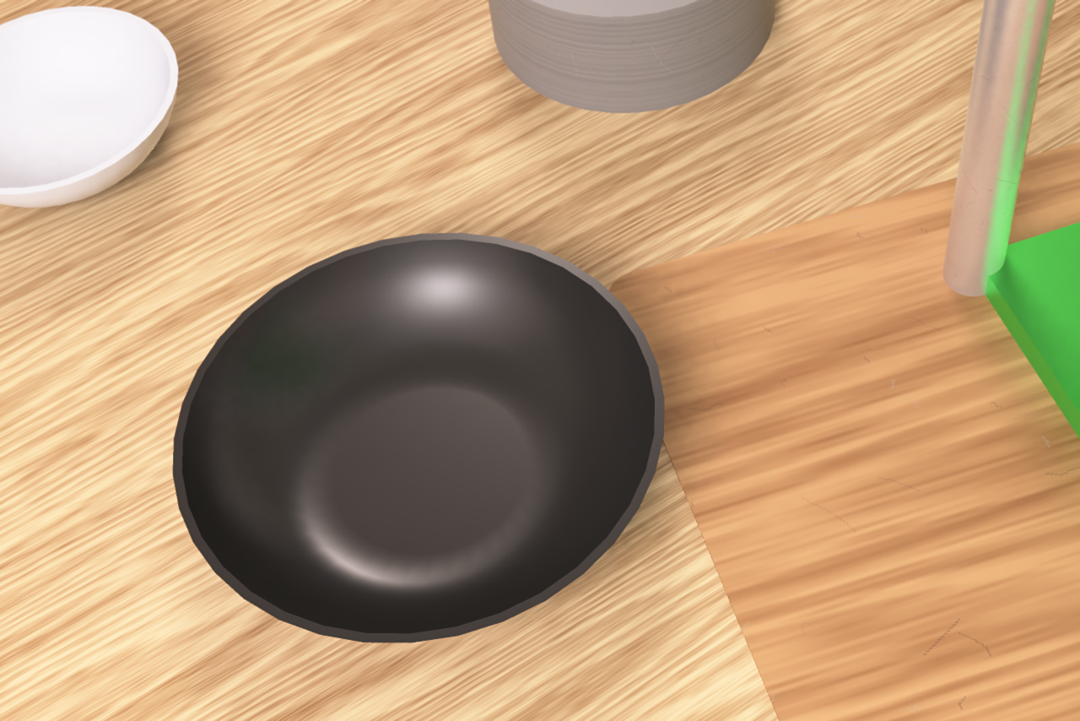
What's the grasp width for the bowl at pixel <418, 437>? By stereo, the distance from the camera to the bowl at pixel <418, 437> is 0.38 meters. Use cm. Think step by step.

Depth ≈ 38.0 cm (as stated)
Edge pixels: (174, 482), (662, 393)
Apparent size = √((662 - 174)² + (482 - 393)²) = 496 px
Focal length ≈ 1610 px
Real size = depth · apparent size / focal length = 38.0 · 496 / 1610 = 11.7 cm
